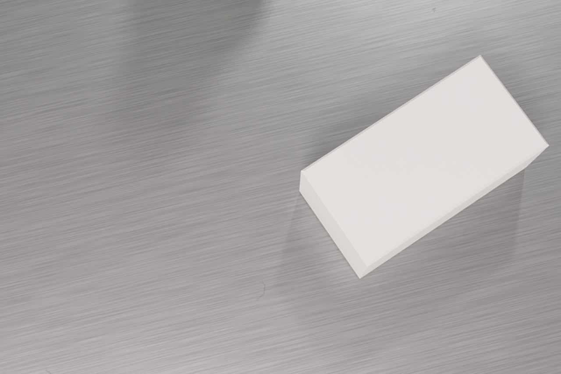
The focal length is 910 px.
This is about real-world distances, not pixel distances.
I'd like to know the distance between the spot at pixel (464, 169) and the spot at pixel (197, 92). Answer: Around 10.5 cm.
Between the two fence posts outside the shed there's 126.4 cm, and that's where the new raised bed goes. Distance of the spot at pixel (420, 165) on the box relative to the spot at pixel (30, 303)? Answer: 14.7 cm or so.
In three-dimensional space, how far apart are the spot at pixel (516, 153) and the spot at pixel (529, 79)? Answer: Looks like 5.2 cm.
